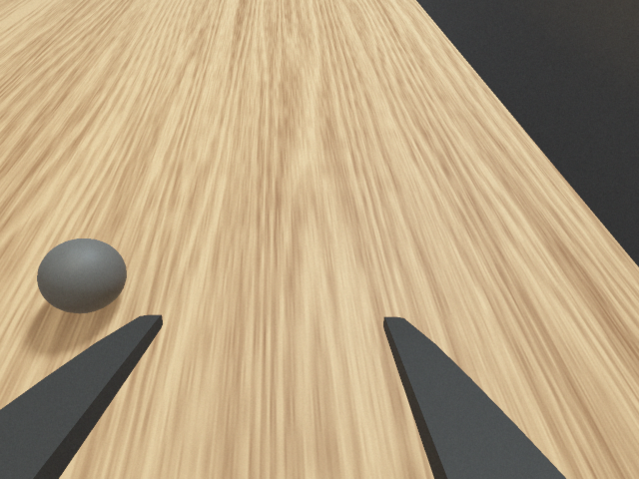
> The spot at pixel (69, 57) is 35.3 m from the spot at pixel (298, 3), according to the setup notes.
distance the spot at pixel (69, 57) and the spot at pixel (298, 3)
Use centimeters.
It looks closer to 35.3 cm, so I'd double-check that 35.3 m.
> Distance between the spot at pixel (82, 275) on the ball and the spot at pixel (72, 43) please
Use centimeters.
Approx. 39.6 cm.
